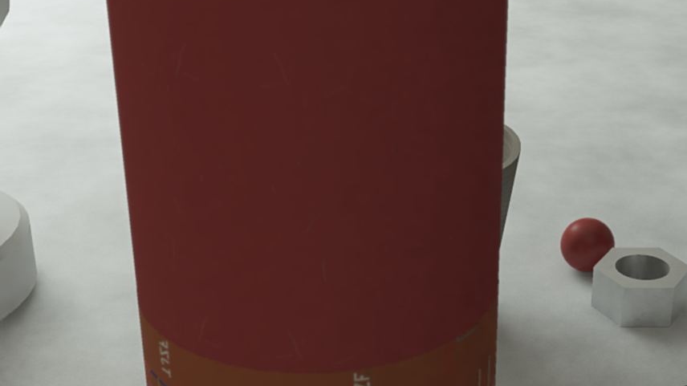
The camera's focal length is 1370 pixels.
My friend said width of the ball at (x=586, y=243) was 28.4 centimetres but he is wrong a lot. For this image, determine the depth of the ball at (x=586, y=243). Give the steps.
True size ≈ 2.5 cm
Endpoints: (567, 262), (603, 223)
Size in pixels = sqrt((603 - 567)^2 + (262 - 223)^2) = 53 px
Depth = focal length * true size / size in pixels = 1370 * 2.5 / 53 = 64.6 cm
